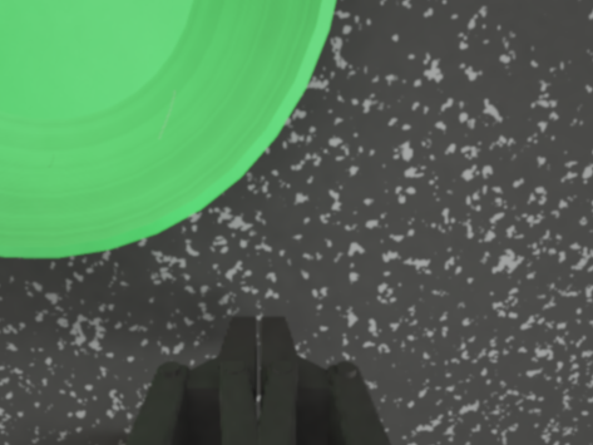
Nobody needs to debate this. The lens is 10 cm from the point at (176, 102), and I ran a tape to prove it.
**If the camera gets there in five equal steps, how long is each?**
That would be 2 cm.

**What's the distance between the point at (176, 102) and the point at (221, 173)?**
Straight line: 2.2 cm.

